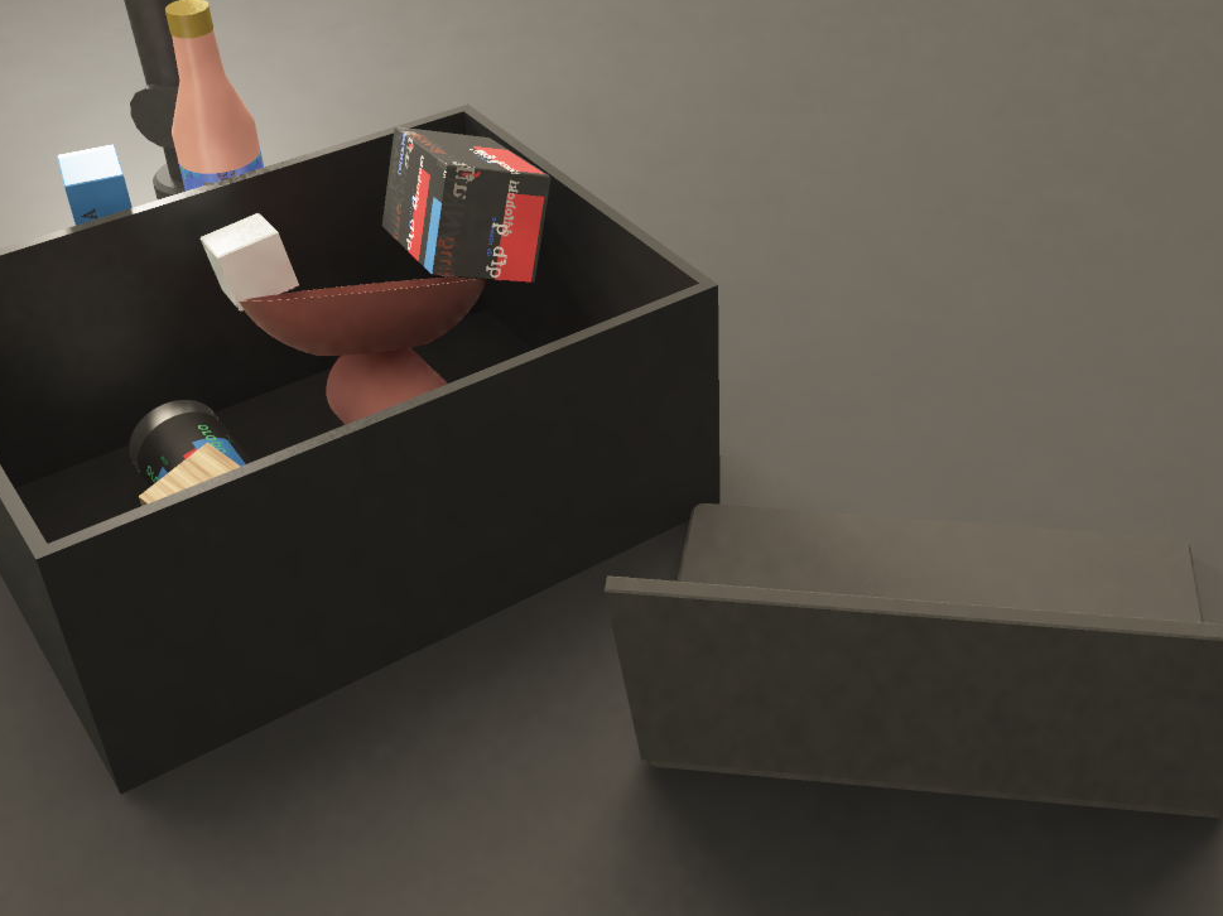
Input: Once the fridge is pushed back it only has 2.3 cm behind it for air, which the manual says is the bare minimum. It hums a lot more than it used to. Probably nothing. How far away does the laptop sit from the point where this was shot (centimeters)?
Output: around 71.5 cm
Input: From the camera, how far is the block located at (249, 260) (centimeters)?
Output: around 100 cm
